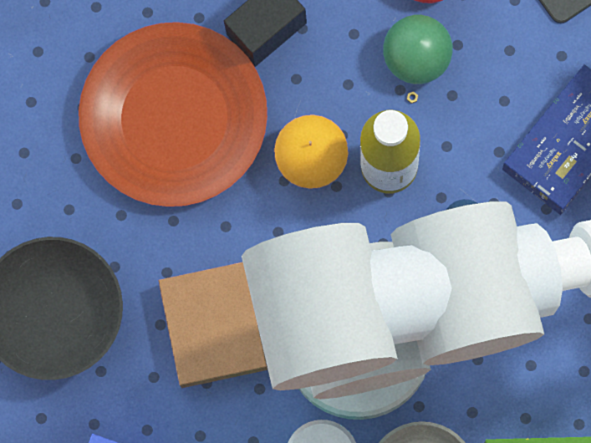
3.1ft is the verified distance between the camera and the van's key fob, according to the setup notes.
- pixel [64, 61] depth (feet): 8.1
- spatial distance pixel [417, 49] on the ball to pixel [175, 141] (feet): 0.8
